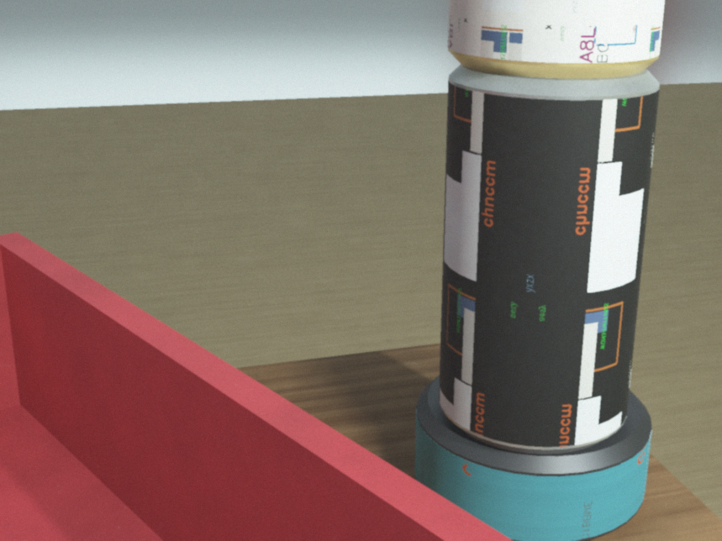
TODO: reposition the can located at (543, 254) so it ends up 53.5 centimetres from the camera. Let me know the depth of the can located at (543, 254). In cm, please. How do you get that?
Real size: about 6.3 cm
Opposite edges: (443, 257), (641, 263)
Apparent size = sqrt((641 - 443)^2 + (263 - 257)^2) = 198 px
Focal length: about 940 px
Depth = focal length * real size / apparent size = 940 * 6.3 / 198 = 29.9 cm
